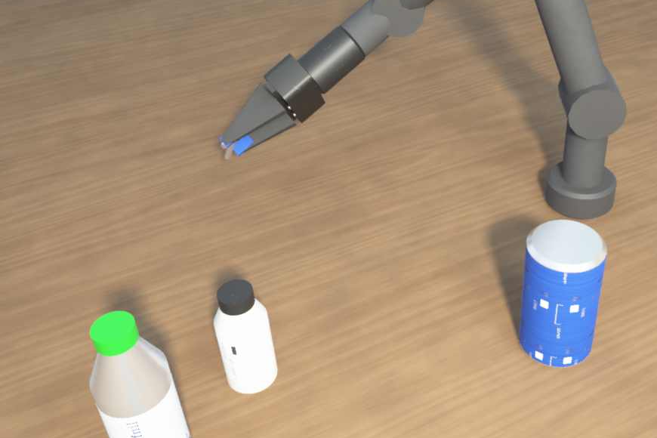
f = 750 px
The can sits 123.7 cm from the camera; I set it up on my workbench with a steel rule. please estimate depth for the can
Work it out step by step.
Depth = 123.7 cm (your figure)
No estimate is needed, so the answer is 123.7 cm.
